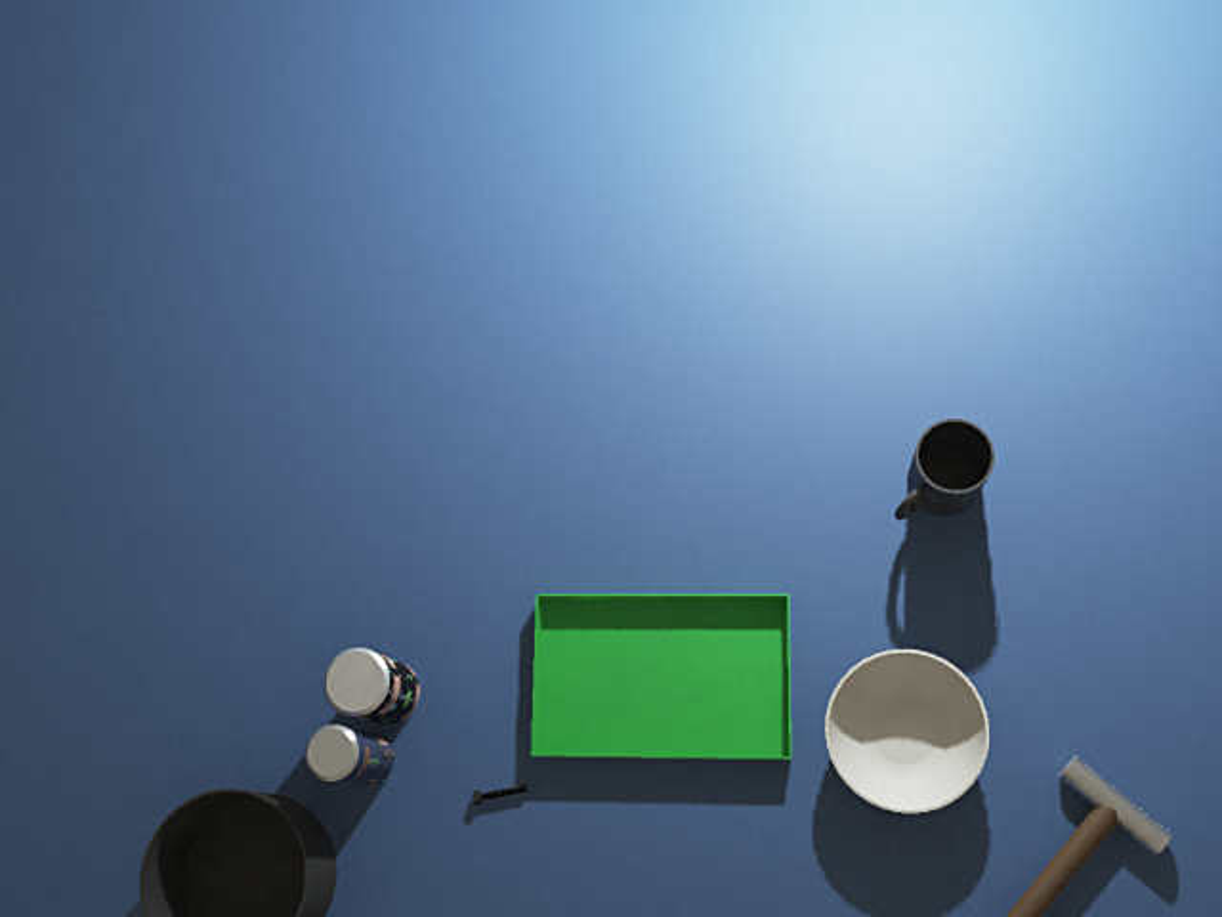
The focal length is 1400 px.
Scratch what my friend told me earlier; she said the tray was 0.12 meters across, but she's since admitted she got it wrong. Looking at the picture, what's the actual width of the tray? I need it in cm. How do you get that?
Distance from the camera ≈ 144.0 cm
Opposite edges: (661, 595), (661, 757)
Span in pixels = 757 - 595 = 162 px
Real span = distance from the camera × span in pixels / focal length = 144.0 × 162 / 1400 = 16.7 cm
